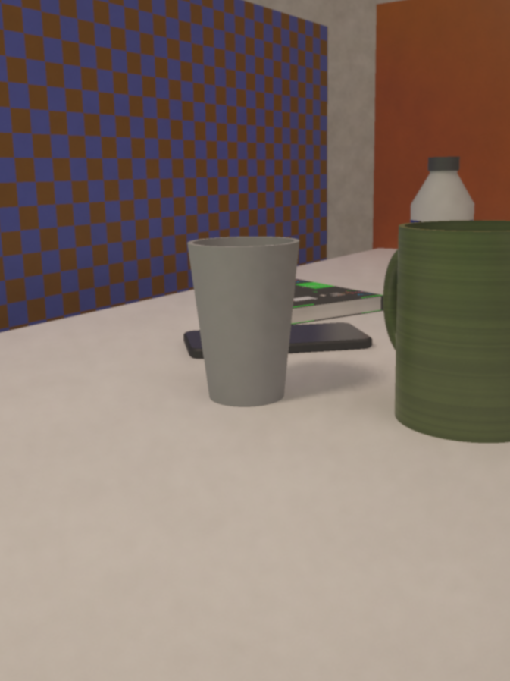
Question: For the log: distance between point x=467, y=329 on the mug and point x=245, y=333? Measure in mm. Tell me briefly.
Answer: approx 126 mm

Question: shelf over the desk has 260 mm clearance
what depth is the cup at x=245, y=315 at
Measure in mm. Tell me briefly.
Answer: Estimated at 418 mm.

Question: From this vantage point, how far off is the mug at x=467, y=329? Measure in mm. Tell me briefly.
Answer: 362 mm, roughly.

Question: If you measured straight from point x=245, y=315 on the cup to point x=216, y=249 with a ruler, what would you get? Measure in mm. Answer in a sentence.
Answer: That's roughly 41 mm.

